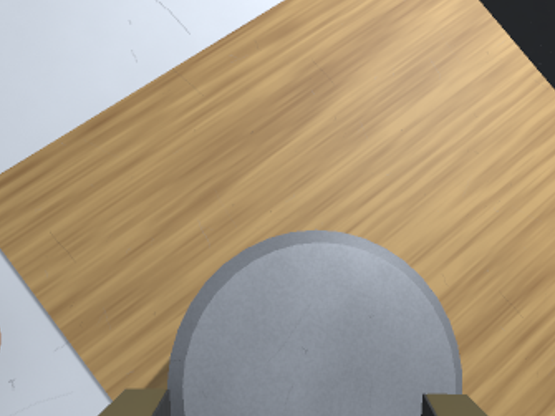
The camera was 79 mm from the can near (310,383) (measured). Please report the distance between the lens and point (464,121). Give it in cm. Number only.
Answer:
20
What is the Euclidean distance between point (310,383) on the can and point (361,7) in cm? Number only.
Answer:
18.7
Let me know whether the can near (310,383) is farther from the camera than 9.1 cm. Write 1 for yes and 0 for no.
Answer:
0
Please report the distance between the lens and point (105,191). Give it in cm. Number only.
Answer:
17.6
